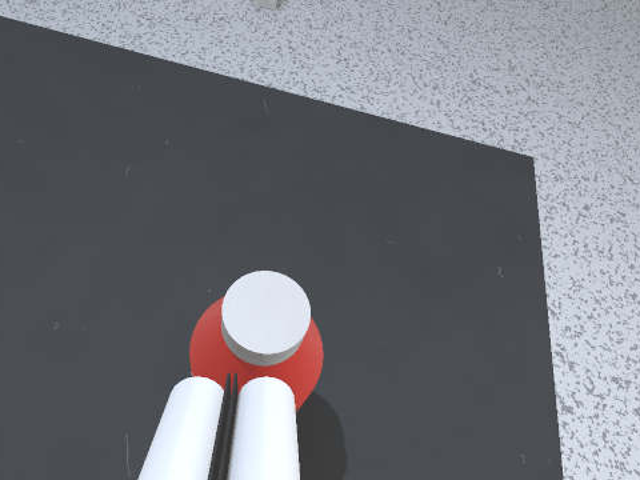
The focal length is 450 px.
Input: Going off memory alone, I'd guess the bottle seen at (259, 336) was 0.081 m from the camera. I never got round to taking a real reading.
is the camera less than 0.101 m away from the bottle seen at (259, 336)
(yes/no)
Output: No
